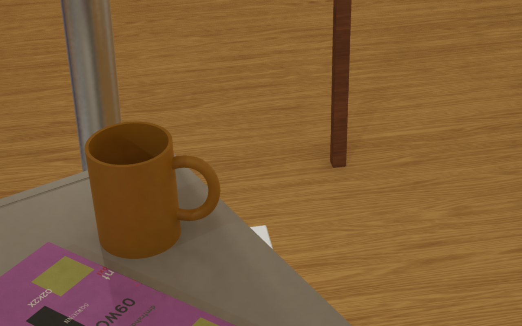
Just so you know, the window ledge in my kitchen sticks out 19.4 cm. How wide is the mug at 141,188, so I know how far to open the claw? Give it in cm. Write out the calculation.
Distance from the camera ≈ 68.8 cm
Edges: (92, 196), (217, 176)
Apparent size = √((217 - 92)² + (196 - 176)²) = 127 px
Focal length ≈ 860 px
True size = distance from the camera × apparent size / focal length = 68.8 × 127 / 860 = 10.2 cm
